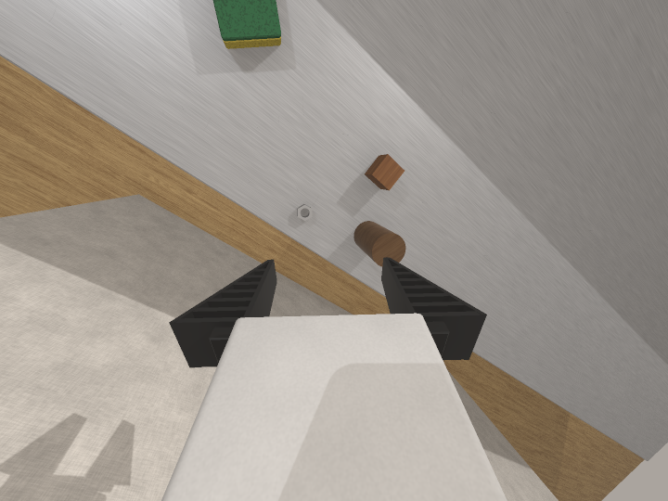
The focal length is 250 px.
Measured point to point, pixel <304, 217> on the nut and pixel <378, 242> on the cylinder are 0.109 meters apart.
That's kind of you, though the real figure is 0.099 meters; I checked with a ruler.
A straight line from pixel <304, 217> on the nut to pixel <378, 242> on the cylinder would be 0.099 meters long.
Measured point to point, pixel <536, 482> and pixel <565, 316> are 0.796 meters apart.
